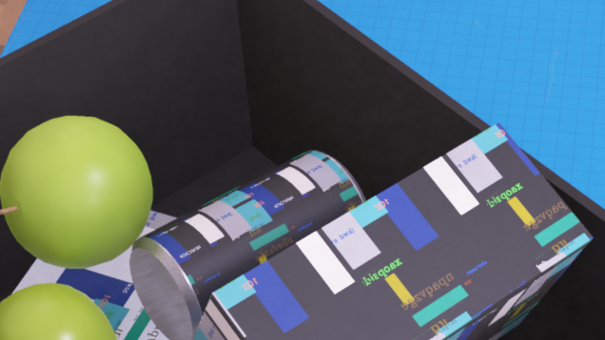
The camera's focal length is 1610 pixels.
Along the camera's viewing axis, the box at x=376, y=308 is 71.3 centimetres out.
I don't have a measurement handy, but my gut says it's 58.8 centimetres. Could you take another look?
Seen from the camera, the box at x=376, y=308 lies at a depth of 71.3 centimetres.
